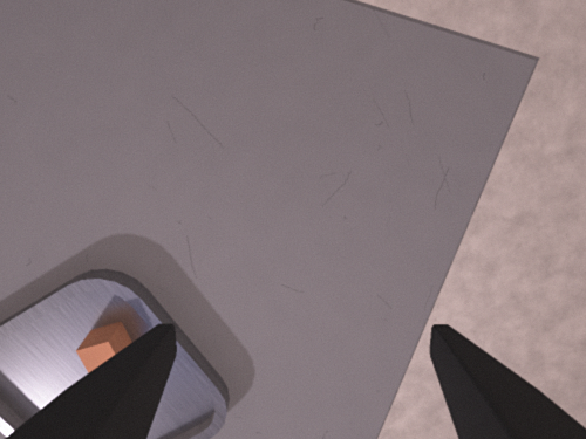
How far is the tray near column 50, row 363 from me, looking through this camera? Approximately 0.29 meters.
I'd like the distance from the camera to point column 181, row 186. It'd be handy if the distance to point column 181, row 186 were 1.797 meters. Approximately 0.251 meters.
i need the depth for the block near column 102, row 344 Approximately 0.261 meters.
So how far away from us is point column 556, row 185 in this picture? Approximately 1.182 meters.
